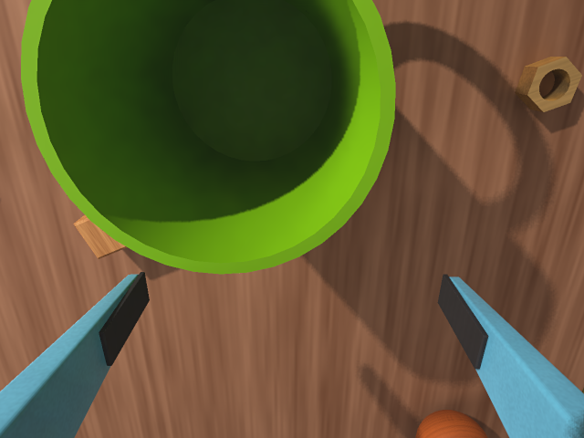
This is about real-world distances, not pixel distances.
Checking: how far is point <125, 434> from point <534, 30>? 31.7 centimeters
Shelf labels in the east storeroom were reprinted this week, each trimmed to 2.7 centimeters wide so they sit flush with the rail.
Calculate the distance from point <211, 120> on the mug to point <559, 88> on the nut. 15.1 centimeters
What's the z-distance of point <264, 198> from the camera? 13 centimeters
